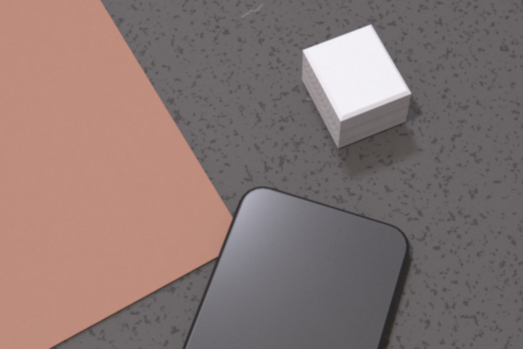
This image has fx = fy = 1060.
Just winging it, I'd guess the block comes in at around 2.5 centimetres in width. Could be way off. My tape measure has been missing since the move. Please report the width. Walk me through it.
Distance ≈ 43.4 cm
Edges: (315, 105), (394, 65)
Span in the image = √((394 − 315)² + (105 − 65)²) = 89 px
Physical span = distance × span in the image / focal length = 43.4 × 89 / 1060 = 3.6 cm
